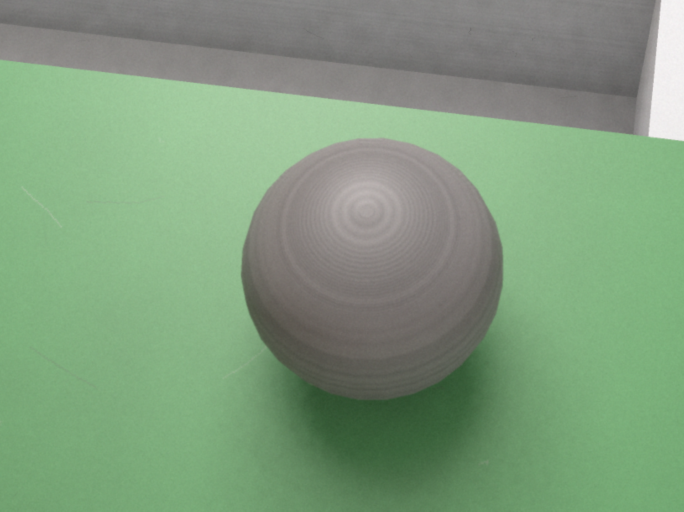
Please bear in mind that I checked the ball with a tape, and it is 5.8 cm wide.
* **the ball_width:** 5.8 cm.
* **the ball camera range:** 34.5 cm.
